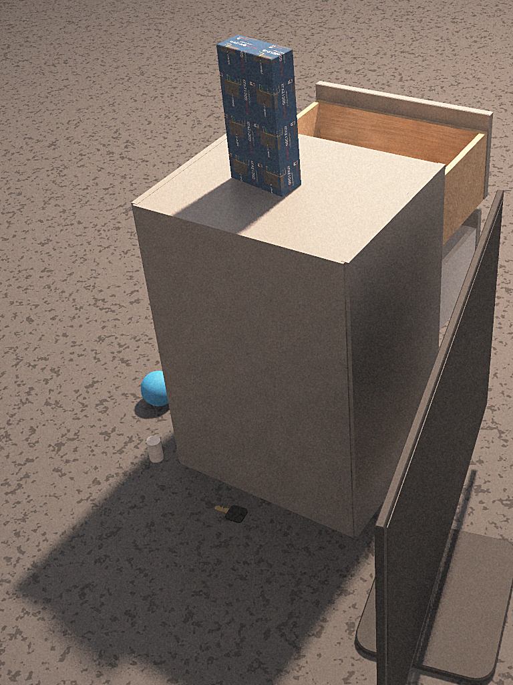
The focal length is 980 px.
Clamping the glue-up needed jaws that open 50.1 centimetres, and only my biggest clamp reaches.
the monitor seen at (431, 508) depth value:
101.3 centimetres.
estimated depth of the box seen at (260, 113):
113.4 centimetres.
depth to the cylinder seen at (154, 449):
146.1 centimetres.
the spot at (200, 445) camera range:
141.5 centimetres.
